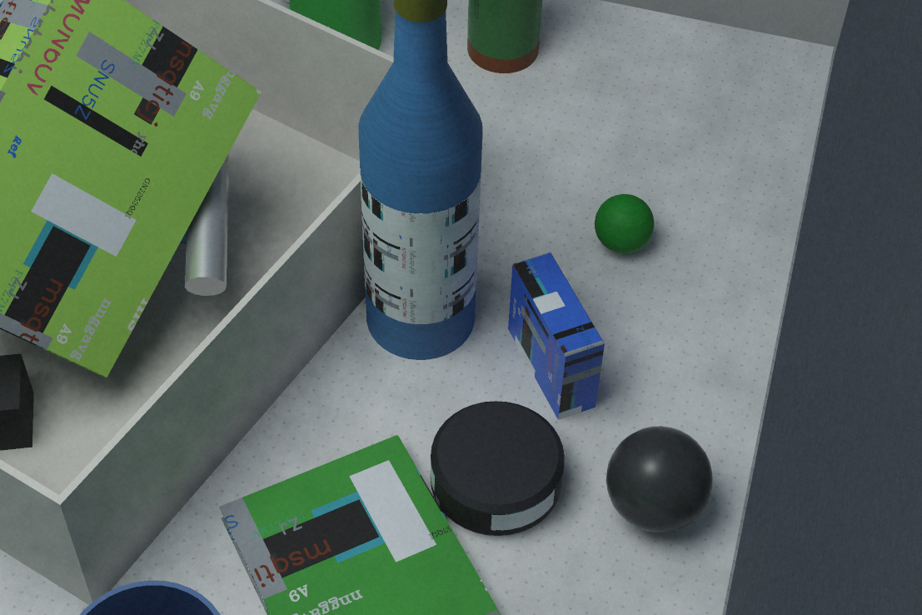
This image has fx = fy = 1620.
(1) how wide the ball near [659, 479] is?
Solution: Something like 6.5 centimeters.
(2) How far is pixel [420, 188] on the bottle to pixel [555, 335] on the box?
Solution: Around 13.7 centimeters, point to point.
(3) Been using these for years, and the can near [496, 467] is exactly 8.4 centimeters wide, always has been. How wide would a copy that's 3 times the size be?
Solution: That would be 25.2 centimeters.
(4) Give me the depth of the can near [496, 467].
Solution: That's 102.6 centimeters.
